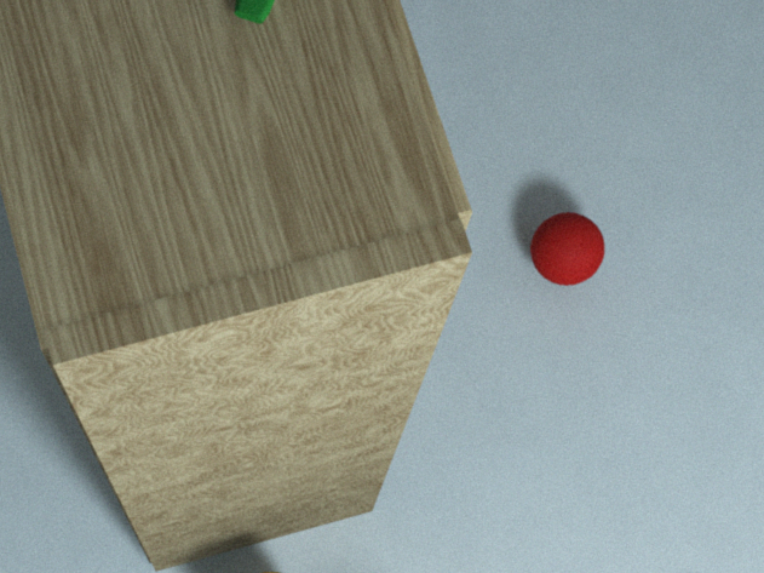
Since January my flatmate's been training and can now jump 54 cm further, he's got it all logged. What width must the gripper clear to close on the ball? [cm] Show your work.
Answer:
Depth ≈ 133.0 cm
Edge pixels: (541, 275), (593, 223)
Size in the image = √((593 - 541)² + (275 - 223)²) = 74 px
Focal length ≈ 1480 px
Actual size = depth × size in the image / focal length = 133.0 × 74 / 1480 = 6.7 cm
